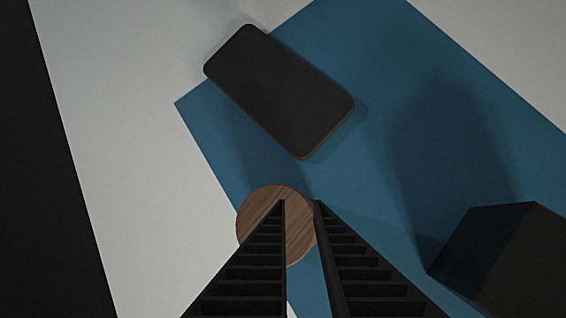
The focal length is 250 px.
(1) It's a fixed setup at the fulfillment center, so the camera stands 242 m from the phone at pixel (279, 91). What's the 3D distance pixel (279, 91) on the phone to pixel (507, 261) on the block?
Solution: 202 mm
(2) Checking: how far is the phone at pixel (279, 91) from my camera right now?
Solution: That 242 m doesn't fit this picture. I'd estimate 242 mm.
